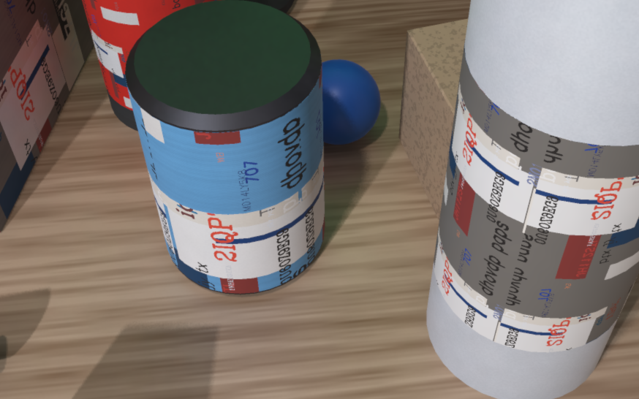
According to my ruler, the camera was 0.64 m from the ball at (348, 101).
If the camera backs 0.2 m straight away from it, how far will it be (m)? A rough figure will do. 0.84 m.
